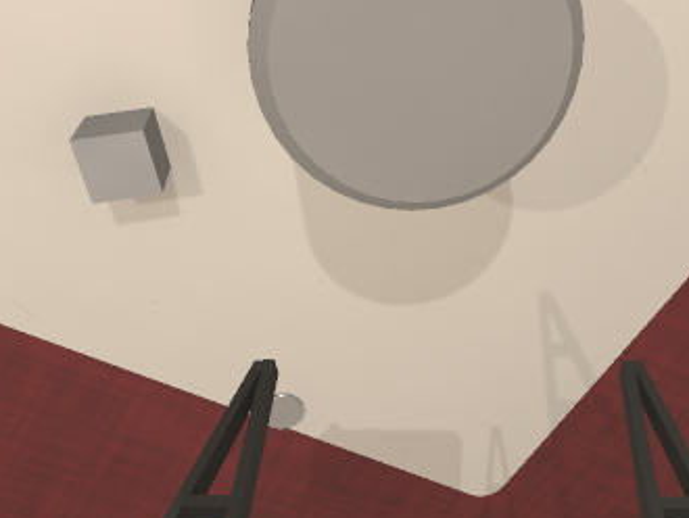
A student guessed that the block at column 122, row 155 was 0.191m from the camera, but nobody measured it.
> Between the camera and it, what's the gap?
0.259m.
